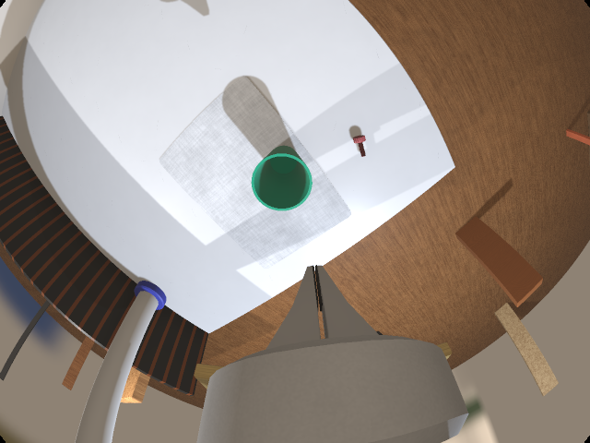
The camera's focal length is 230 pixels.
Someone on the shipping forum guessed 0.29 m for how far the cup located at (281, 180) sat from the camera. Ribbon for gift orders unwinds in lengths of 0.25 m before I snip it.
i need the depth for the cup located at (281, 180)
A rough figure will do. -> Approx. 0.33 m
